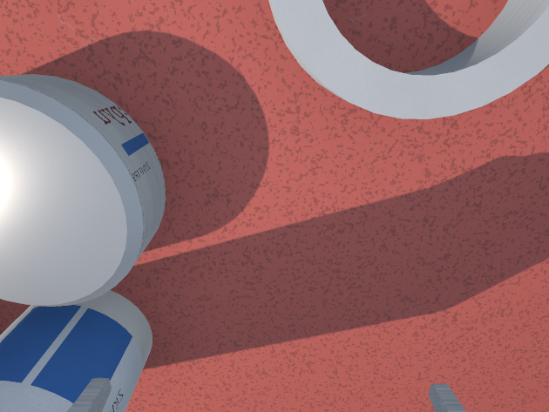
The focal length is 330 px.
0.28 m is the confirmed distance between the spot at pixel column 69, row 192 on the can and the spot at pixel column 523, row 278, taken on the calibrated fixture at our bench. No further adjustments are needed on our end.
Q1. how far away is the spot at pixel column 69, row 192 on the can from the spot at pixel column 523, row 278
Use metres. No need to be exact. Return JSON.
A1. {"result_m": 0.28}

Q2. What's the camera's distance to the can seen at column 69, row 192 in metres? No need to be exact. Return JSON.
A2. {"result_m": 0.15}

